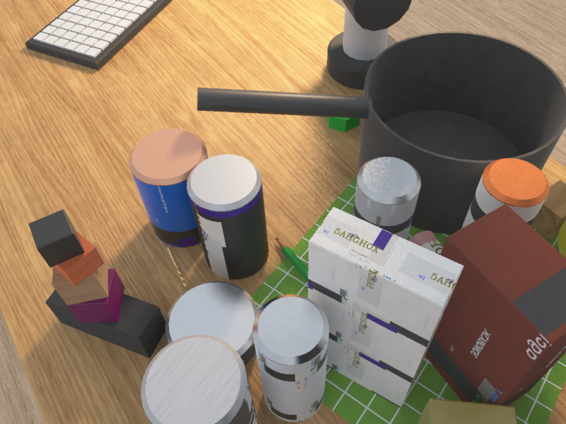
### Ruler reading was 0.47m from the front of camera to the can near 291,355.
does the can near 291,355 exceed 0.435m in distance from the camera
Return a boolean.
True

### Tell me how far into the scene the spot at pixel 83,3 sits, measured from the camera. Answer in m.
1.108m

